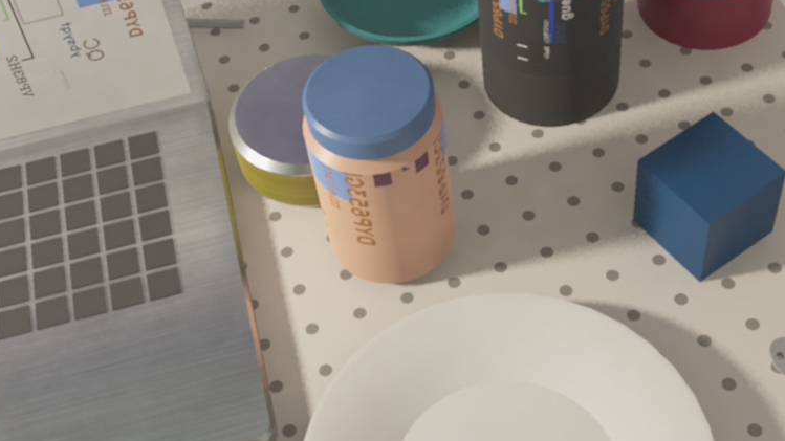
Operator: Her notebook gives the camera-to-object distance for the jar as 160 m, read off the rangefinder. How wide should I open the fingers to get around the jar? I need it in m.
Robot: 0.061 m
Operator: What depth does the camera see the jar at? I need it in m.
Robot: Roughly 0.55 m. The 160 m figure must have the wrong number or unit.
